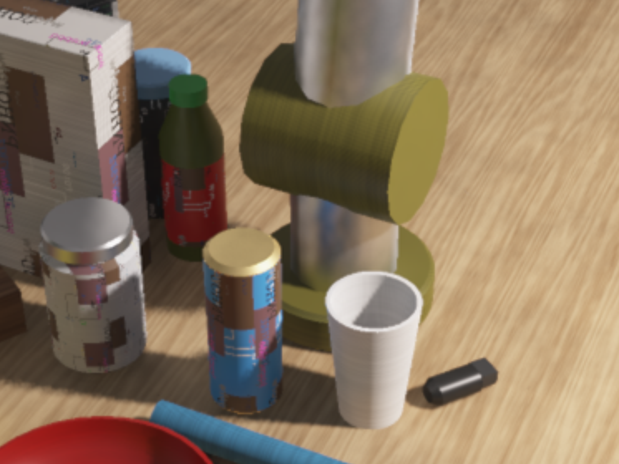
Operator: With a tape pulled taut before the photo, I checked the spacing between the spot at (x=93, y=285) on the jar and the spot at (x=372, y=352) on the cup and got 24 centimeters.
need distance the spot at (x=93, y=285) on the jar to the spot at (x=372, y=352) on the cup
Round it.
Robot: 24 centimeters
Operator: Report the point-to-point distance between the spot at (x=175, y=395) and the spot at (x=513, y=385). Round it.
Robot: about 29 centimeters
